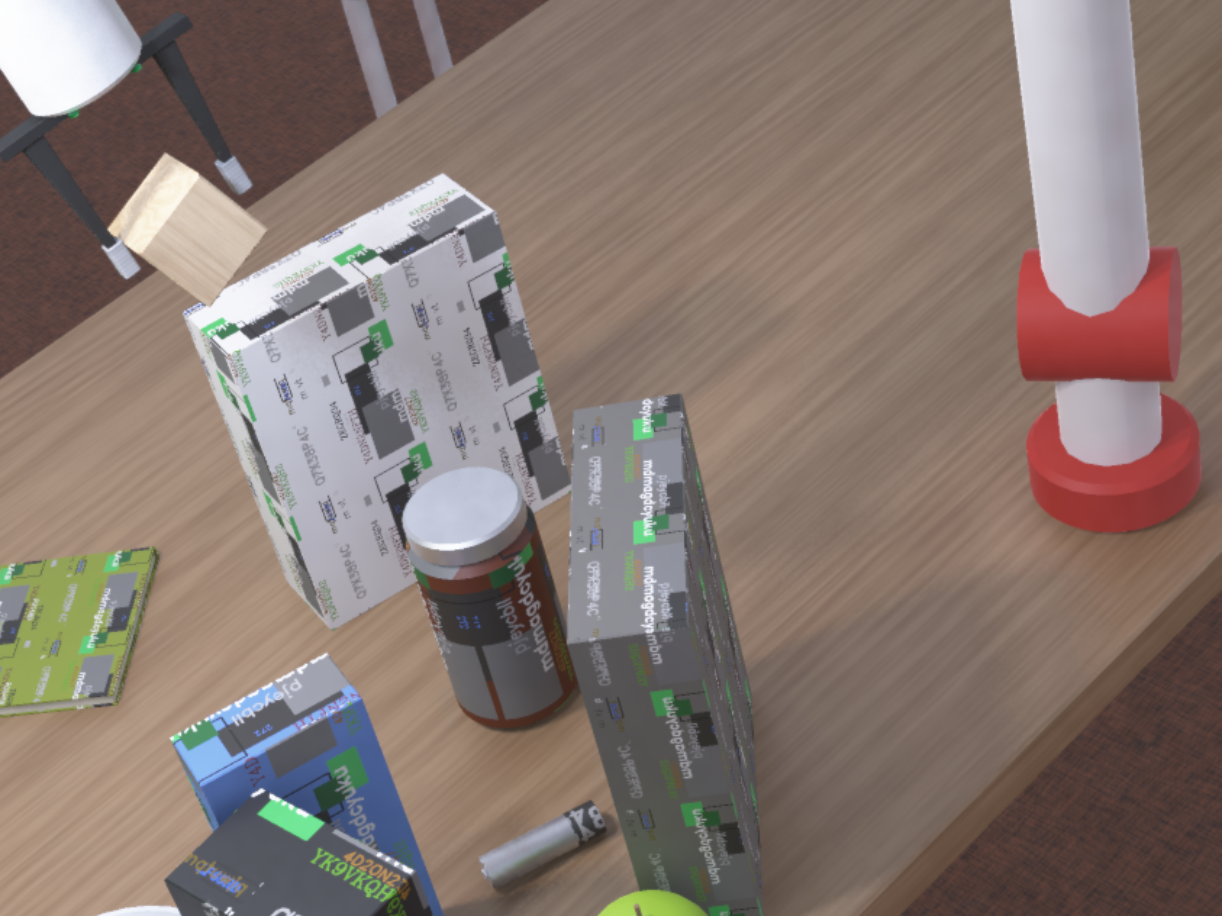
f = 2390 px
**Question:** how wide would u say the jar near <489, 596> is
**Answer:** 0.07 m

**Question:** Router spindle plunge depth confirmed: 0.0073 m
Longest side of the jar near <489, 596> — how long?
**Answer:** 0.14 m

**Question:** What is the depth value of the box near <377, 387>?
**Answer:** 1.32 m

